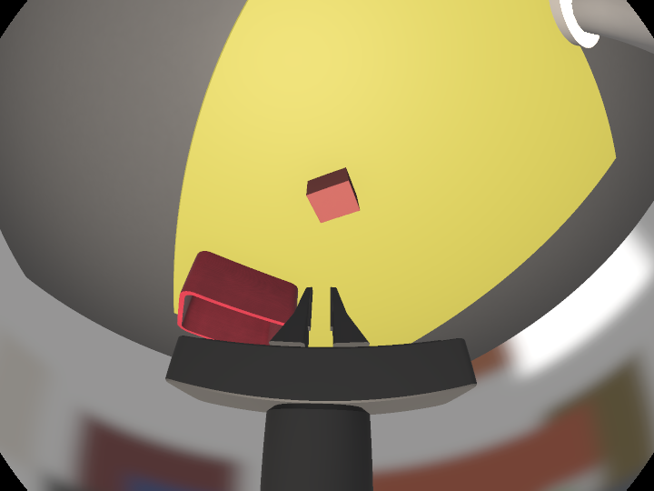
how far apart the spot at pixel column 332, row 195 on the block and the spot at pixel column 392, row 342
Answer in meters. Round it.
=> 0.44 m.
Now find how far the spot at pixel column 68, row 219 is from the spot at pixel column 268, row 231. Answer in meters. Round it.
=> 2.52 m.
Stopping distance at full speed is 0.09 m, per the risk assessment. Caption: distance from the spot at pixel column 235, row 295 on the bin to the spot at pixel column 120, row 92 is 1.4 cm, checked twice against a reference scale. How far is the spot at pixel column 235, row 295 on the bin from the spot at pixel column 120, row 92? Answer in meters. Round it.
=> That 1.4 cm doesn't fit this picture. I'd estimate 1.42 m.
